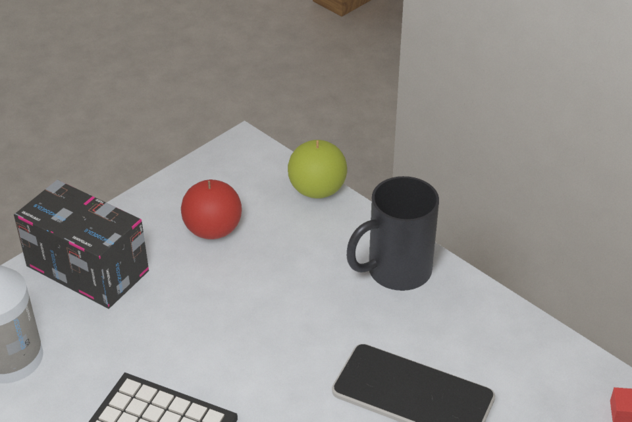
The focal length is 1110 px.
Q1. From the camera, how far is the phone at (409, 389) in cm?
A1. Approximately 112.8 cm.

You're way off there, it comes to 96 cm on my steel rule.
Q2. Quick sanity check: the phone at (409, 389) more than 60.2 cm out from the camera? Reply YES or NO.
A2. YES.

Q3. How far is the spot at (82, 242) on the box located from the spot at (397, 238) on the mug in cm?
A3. Approximately 28.7 cm.

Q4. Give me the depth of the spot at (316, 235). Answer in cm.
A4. Approximately 111.3 cm.

